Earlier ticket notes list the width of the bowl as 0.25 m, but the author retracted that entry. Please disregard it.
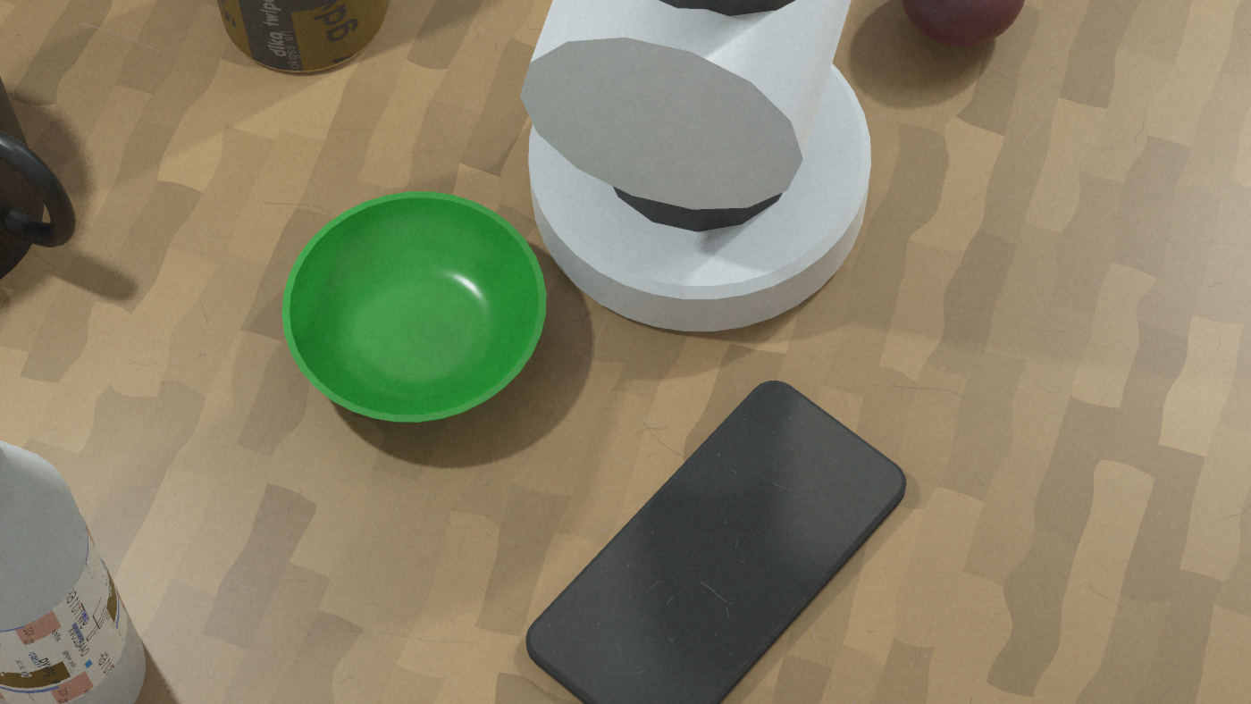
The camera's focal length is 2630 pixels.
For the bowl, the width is 0.106 m.
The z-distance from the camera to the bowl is 1.093 m.
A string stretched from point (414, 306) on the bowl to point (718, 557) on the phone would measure 0.17 m.
